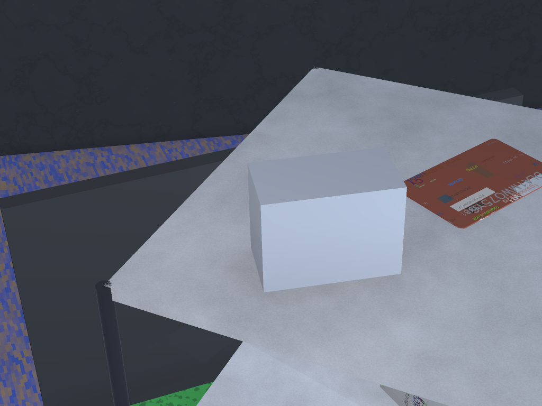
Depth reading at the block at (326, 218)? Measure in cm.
Roughly 46.7 centimeters
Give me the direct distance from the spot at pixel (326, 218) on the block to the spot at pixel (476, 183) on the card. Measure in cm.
Roughly 13.3 centimeters
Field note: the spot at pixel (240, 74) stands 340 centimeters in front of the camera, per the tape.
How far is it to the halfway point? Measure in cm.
170 centimeters
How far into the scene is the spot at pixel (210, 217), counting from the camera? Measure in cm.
Roughly 58.1 centimeters
